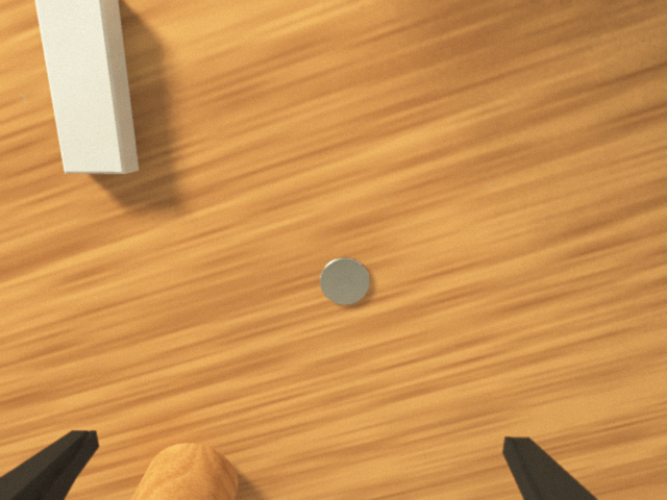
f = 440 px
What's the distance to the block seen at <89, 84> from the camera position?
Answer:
About 15.9 centimetres.
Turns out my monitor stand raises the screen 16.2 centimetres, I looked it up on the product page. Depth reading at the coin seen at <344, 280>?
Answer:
19.1 centimetres or so.
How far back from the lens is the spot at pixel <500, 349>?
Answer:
The spot at pixel <500, 349> sits about 20.2 centimetres away.
